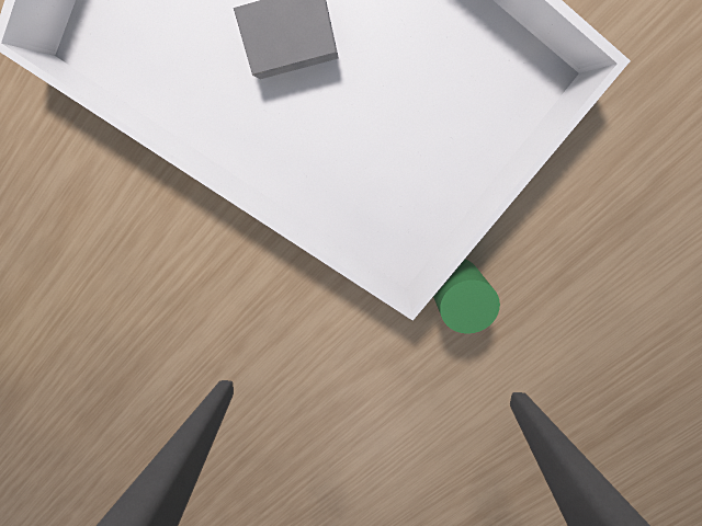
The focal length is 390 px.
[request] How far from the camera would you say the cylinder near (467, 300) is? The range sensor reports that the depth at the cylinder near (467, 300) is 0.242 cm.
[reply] About 0.242 meters, going by the photo. Is 0.242 cm a typo?
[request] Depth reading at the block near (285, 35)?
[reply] Roughly 0.216 meters
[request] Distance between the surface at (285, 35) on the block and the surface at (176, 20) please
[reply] Roughly 0.073 meters
